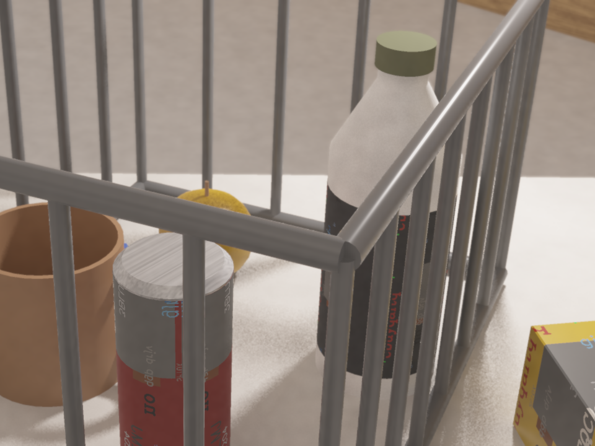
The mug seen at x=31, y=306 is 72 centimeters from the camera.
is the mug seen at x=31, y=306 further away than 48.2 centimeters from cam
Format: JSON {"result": true}
